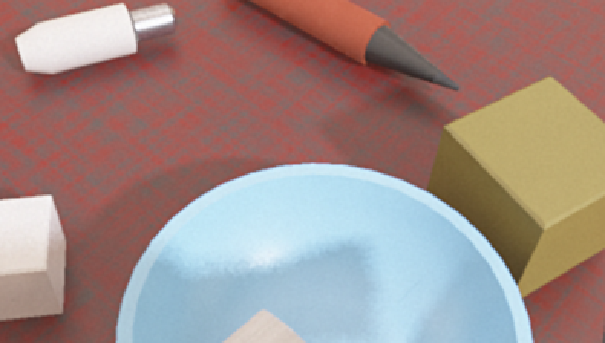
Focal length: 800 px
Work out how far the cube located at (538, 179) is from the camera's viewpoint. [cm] 17.6
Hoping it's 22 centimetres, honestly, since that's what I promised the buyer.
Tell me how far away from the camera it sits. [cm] 17.6
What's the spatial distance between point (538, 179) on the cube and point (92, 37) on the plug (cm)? 13.1
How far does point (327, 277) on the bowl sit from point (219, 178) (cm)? 4.3
